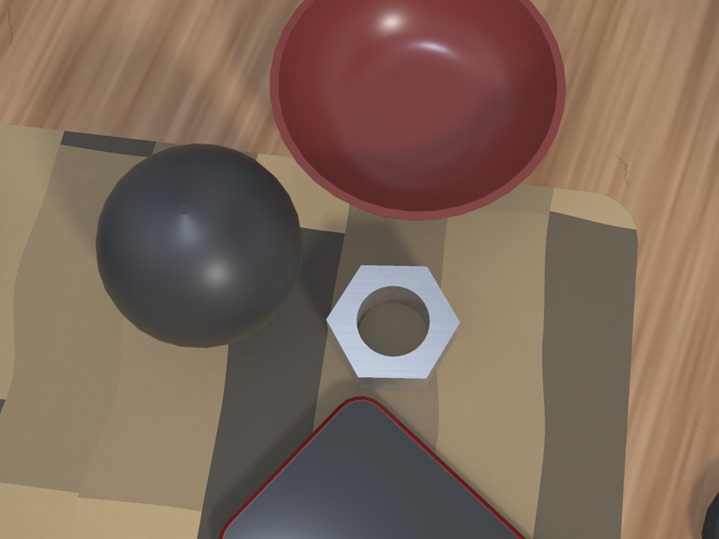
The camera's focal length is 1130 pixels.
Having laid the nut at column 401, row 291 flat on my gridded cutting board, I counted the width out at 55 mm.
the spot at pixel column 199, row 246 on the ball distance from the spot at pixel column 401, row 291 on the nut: 100 mm
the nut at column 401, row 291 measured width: 55 mm
